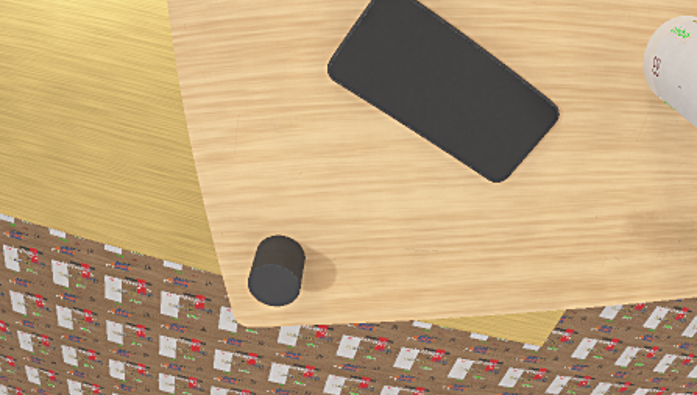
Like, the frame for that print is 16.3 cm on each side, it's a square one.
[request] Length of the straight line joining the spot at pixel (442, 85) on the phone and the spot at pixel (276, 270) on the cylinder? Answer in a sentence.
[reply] Measured in 3D, the distance from the spot at pixel (442, 85) on the phone to the spot at pixel (276, 270) on the cylinder is 17.3 cm.
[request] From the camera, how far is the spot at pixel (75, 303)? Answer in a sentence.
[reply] The distance between the lens and the spot at pixel (75, 303) is 151.4 cm.
